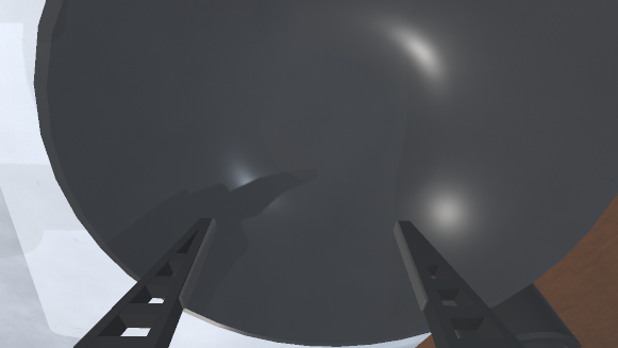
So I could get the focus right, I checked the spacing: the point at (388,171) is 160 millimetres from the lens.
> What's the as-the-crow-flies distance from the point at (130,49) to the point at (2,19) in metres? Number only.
0.096
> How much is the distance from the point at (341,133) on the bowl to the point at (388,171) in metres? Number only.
0.036
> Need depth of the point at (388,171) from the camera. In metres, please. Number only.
0.16
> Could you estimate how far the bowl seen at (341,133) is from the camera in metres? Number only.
0.15
